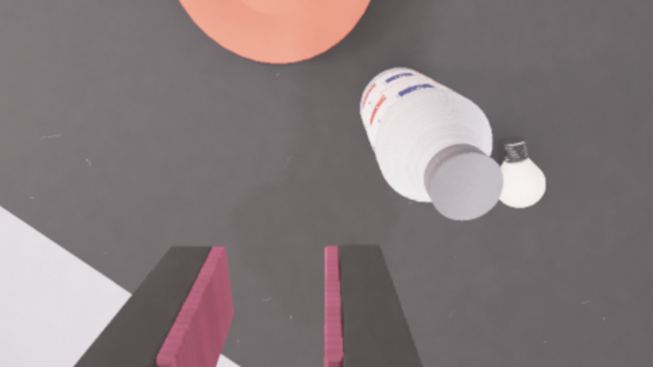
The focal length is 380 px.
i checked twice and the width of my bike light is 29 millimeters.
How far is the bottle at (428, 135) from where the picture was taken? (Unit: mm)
171 millimeters.
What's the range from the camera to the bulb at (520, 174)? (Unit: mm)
291 millimeters.
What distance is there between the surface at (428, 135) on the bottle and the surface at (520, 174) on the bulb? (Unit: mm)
160 millimeters.
